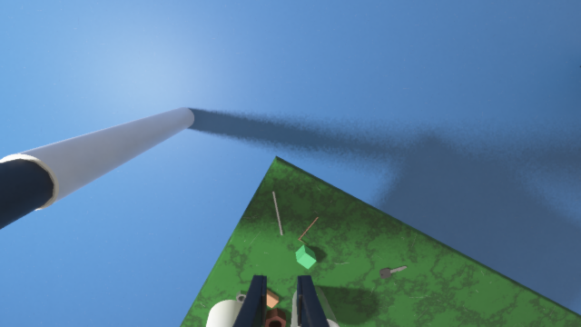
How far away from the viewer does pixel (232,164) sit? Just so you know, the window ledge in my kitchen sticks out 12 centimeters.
126.6 centimeters
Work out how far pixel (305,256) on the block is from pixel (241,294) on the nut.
14.6 centimeters
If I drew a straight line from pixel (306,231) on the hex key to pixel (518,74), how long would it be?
138.2 centimeters
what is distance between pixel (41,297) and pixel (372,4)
208.9 centimeters
